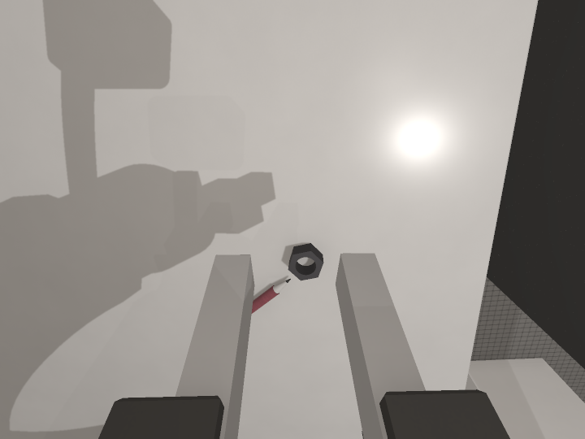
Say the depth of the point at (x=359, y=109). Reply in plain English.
The depth of the point at (x=359, y=109) is 18 centimetres.
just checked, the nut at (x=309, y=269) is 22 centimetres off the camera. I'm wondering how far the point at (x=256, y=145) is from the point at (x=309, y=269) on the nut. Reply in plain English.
The distance from the point at (x=309, y=269) on the nut to the point at (x=256, y=145) is 11 centimetres.
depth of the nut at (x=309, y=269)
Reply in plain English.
Relative to the camera, the nut at (x=309, y=269) sits at a depth of 22 centimetres.
